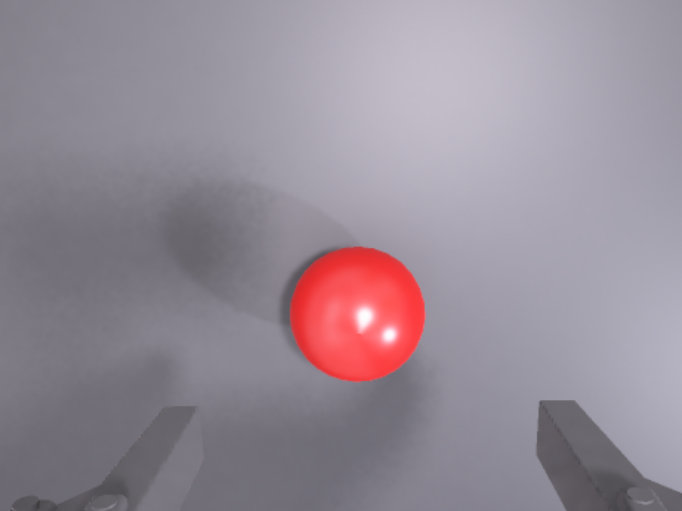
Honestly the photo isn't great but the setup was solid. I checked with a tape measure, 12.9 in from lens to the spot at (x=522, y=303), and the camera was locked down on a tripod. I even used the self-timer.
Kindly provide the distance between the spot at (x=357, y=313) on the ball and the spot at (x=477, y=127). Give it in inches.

about 4.7 in

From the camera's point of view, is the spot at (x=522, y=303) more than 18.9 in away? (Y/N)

N

